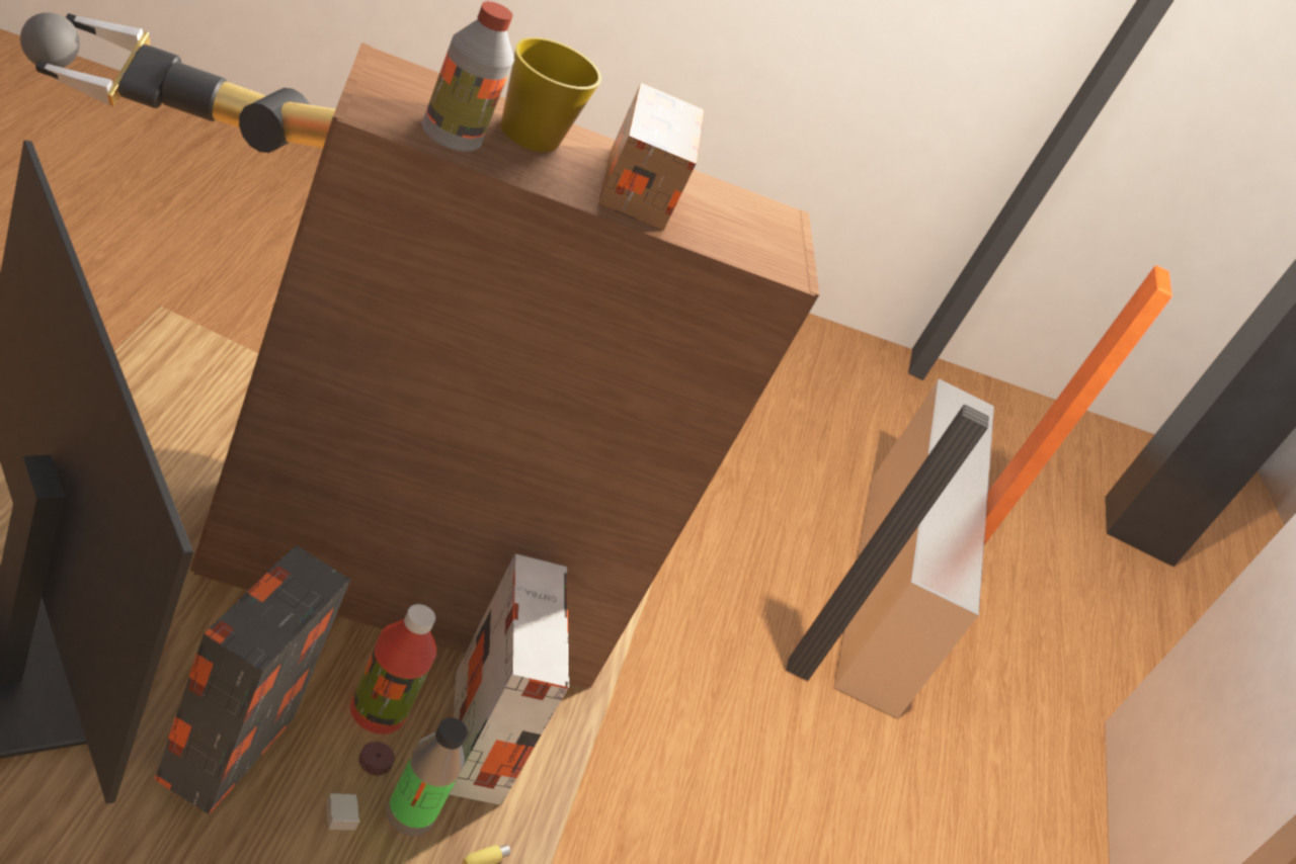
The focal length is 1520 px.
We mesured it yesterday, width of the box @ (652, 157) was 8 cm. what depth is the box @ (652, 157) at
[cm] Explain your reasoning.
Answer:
Real size ~ 8.0 cm (as stated)
Endpoints: (615, 141), (690, 173)
Size in pixels = sqrt((690 - 615)**2 + (173 - 141)**2) = 82 px
Depth = focal length * real size / size in pixels = 1520 * 8.0 / 82 = 148.3 cm
